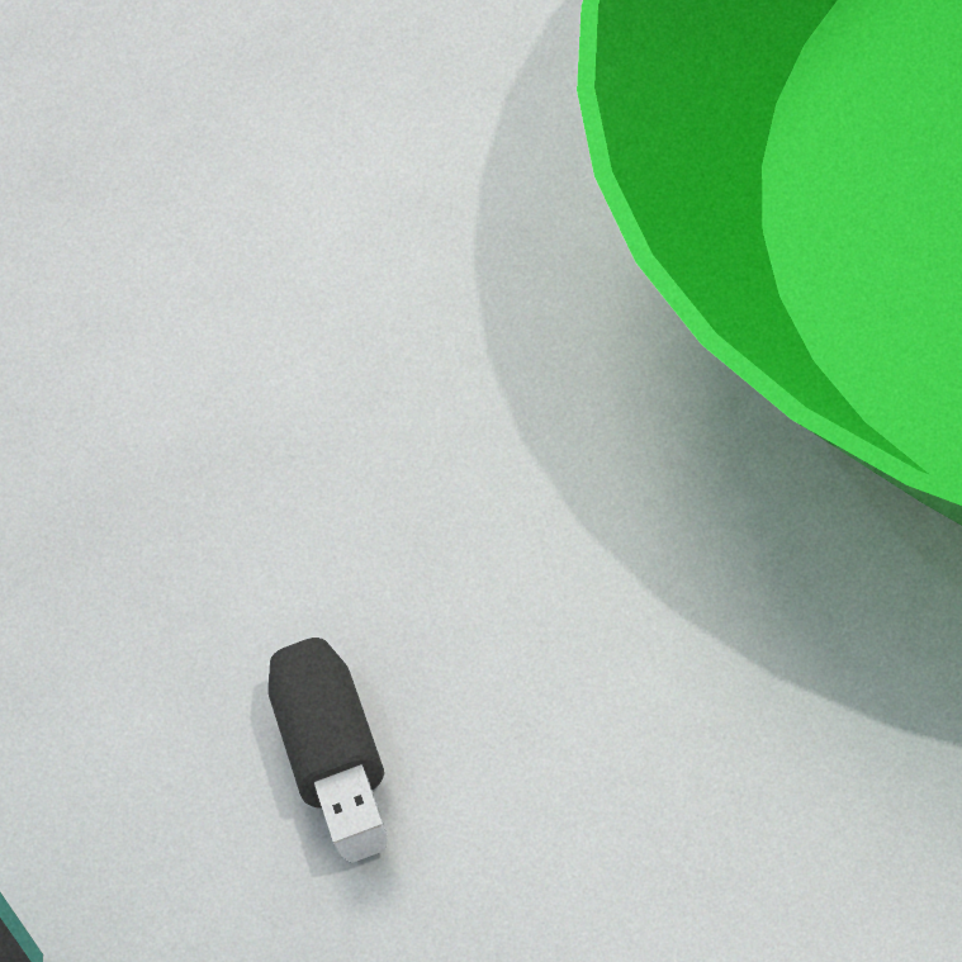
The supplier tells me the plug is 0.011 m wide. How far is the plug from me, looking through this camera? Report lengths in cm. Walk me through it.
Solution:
Actual size ≈ 1.1 cm, as given
Edges: (291, 764), (372, 735)
Size in the image = √((372 - 291)² + (764 - 735)²) = 86 px
Focal length ≈ 2540 px
Distance = focal length × actual size / size in the image = 2540 × 1.1 / 86 = 32.5 cm
